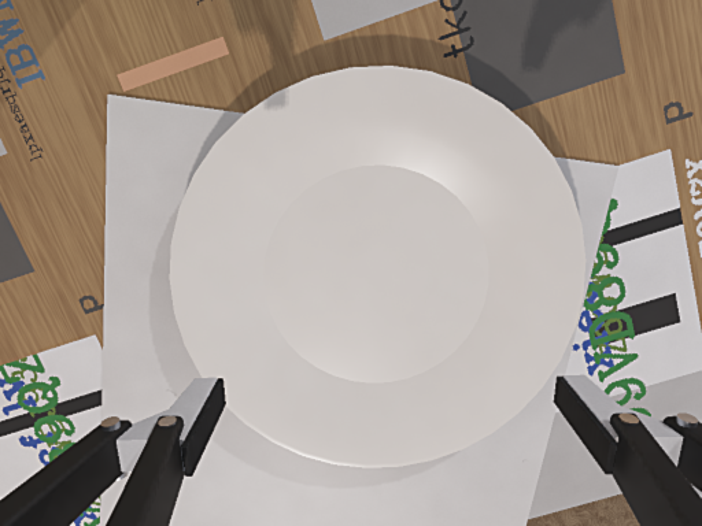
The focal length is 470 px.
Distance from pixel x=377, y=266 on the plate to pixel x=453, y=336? 2.5 inches
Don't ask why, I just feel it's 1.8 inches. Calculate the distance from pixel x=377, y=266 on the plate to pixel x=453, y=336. 2.5 inches
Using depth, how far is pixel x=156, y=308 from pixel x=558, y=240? 9.3 inches
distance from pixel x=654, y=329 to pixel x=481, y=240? 4.9 inches
